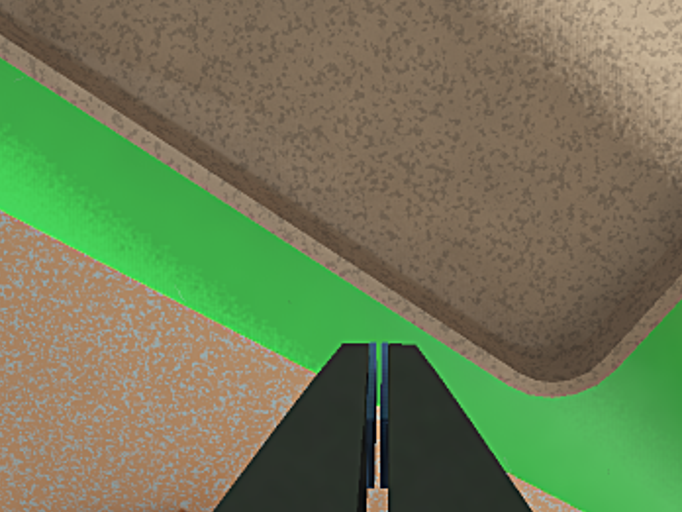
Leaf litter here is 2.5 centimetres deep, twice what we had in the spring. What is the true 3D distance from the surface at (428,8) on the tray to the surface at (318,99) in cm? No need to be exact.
Roughly 5 centimetres
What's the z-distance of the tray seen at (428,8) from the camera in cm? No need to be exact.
Roughly 21 centimetres
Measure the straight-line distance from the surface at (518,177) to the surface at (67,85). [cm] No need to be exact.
Roughly 15 centimetres
